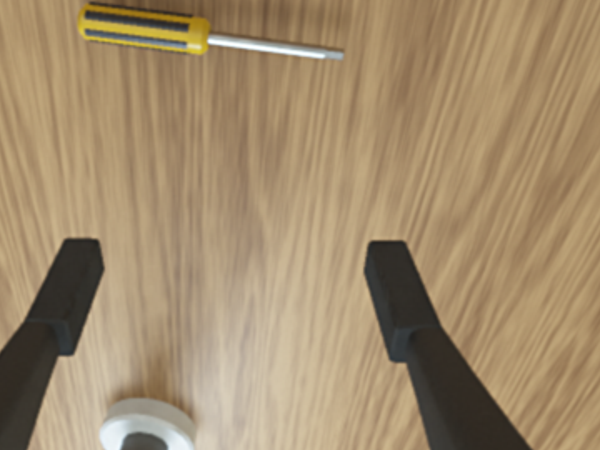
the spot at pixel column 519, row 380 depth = 0.436 m
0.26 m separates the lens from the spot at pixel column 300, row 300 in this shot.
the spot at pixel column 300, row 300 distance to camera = 0.26 m
